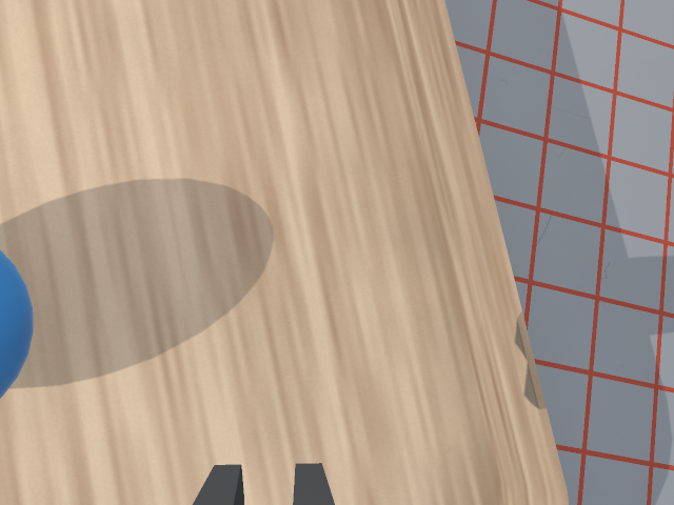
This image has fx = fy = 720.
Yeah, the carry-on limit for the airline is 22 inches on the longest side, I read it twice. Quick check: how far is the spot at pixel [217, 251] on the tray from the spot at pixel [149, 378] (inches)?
I'd say 1.6 inches.
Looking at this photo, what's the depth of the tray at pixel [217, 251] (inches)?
It's roughly 8.1 inches from the lens.
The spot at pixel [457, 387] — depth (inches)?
I'd estimate 8.6 inches.
